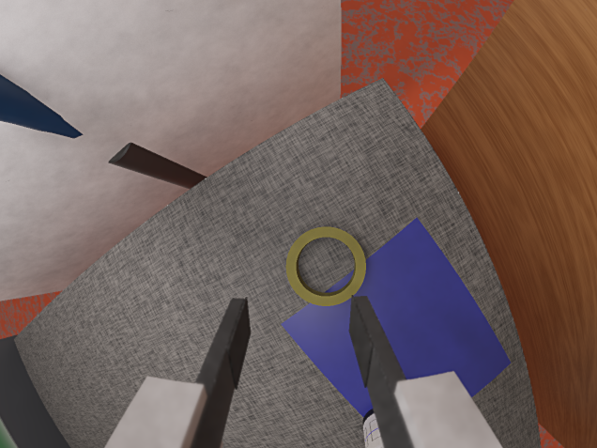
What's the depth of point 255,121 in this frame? 58.6 cm.
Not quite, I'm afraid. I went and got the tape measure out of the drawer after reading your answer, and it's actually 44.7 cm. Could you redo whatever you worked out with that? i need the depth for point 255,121 44.7 cm.
